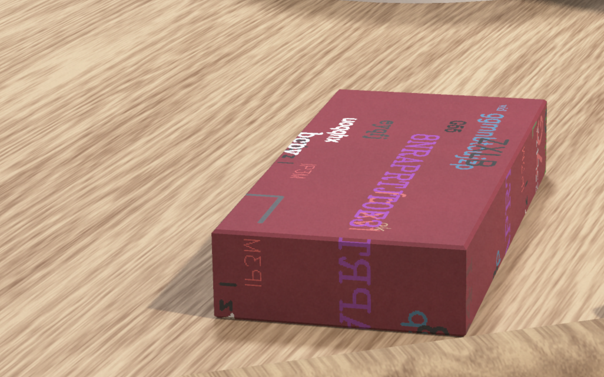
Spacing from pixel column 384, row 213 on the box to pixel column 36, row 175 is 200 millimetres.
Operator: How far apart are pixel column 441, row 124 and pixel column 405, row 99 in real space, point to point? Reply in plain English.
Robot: 38 millimetres
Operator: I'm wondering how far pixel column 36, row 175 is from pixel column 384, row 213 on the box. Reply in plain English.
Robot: It comes to 200 millimetres.
